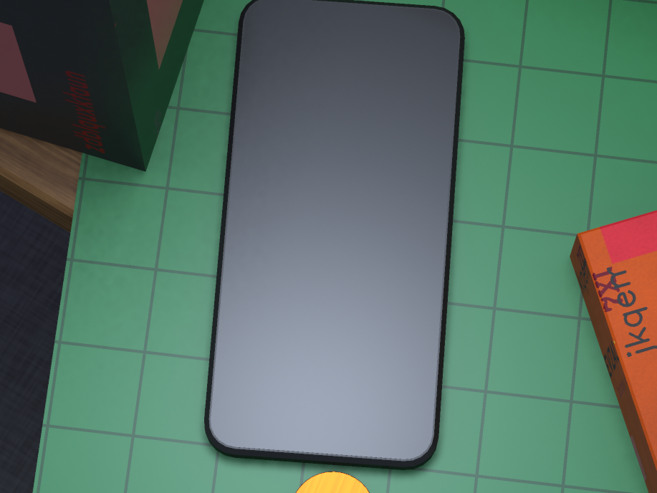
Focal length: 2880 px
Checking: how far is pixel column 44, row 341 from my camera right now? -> 1595 mm, roughly.
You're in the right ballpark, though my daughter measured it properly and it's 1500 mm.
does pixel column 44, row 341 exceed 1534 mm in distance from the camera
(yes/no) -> no
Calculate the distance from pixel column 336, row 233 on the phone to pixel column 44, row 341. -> It comes to 701 mm.
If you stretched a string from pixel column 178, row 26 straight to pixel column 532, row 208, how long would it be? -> It comes to 115 mm.
